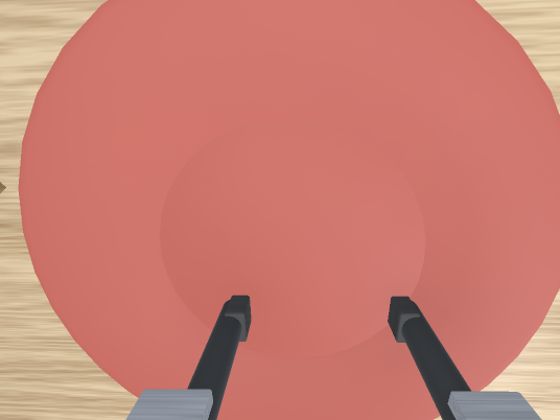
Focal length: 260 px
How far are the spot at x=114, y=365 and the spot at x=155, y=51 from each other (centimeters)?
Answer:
16.4 cm
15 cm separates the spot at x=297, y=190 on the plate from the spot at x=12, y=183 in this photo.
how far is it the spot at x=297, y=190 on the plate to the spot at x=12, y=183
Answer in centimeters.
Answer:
15 cm
